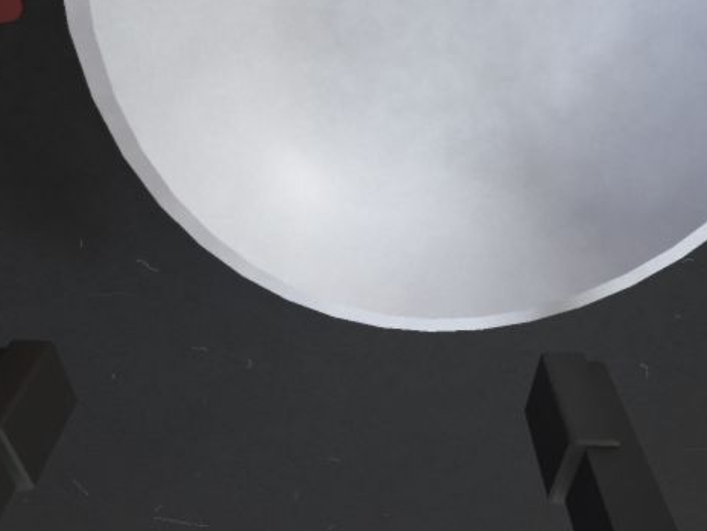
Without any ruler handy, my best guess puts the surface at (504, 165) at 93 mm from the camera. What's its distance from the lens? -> 107 mm.
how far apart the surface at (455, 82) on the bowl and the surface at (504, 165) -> 18 mm.
